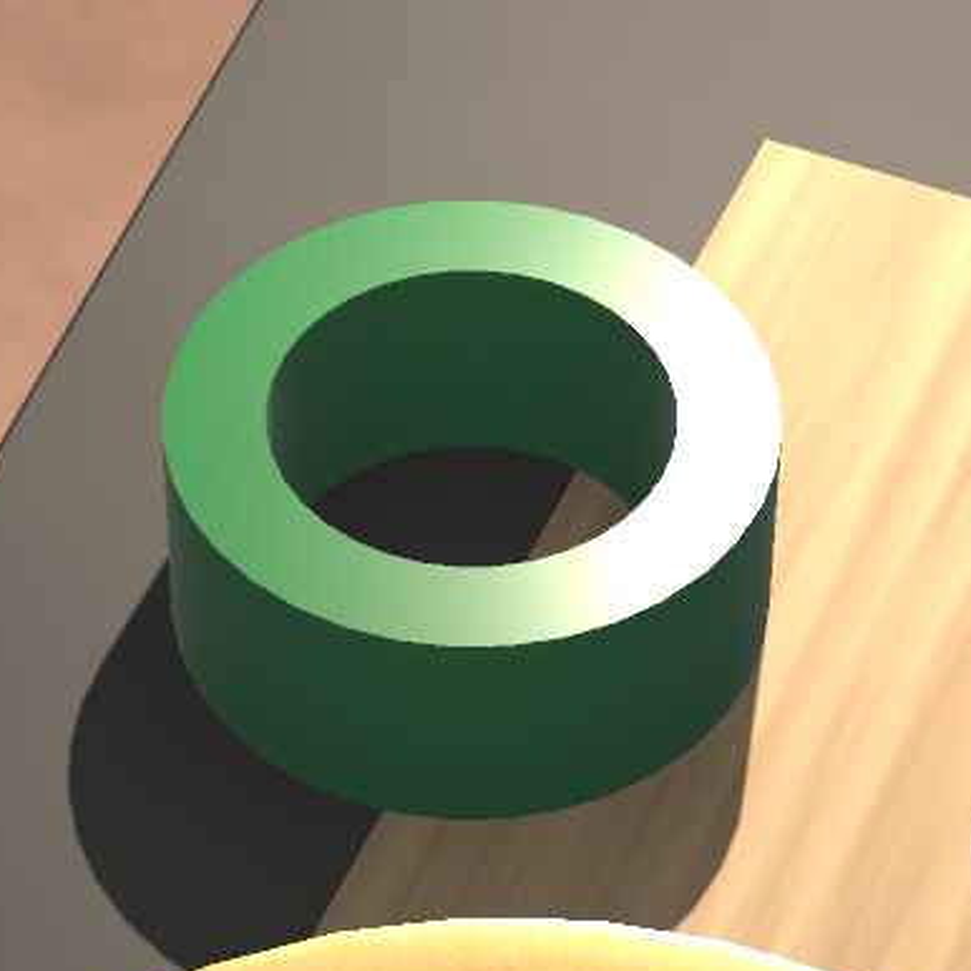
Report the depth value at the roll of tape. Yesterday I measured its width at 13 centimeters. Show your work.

True size ≈ 13.0 cm (given)
Edge pixels: (167, 510), (776, 510)
Apparent size = 776 − 167 = 609 px
Focal length ≈ 5320 px
Distance from the camera = focal length × true size / apparent size = 5320 × 13.0 / 609 = 113.6 cm
